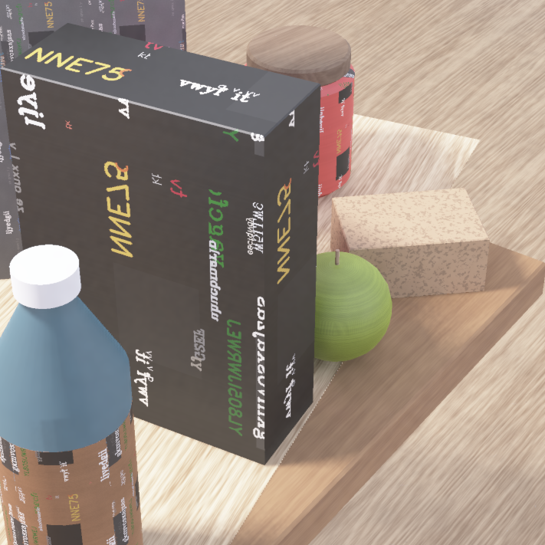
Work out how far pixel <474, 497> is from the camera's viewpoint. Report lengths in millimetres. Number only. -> 1733
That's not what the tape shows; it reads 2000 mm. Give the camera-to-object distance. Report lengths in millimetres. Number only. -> 2000
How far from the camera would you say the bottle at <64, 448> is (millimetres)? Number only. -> 714
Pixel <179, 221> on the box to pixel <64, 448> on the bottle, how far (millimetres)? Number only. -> 171
